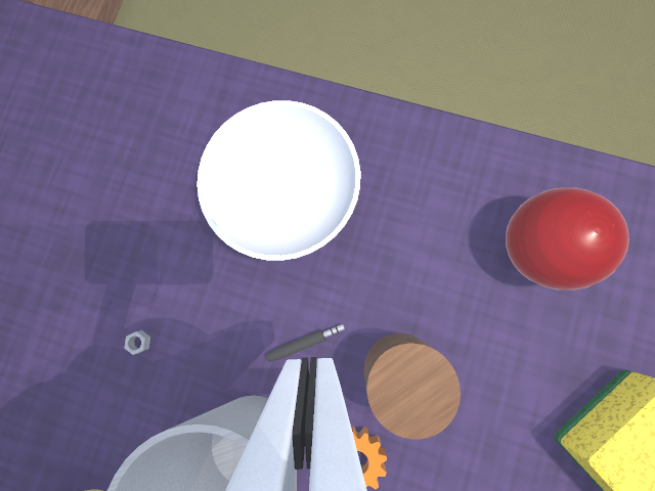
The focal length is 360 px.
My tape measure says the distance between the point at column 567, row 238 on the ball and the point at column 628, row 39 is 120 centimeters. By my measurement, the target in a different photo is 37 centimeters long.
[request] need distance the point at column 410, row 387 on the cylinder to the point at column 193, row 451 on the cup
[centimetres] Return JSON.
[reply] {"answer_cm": 10.8}
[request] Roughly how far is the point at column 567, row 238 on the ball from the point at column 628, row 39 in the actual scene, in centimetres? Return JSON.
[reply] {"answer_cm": 120}
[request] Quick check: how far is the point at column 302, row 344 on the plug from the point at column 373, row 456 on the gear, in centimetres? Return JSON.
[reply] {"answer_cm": 6.4}
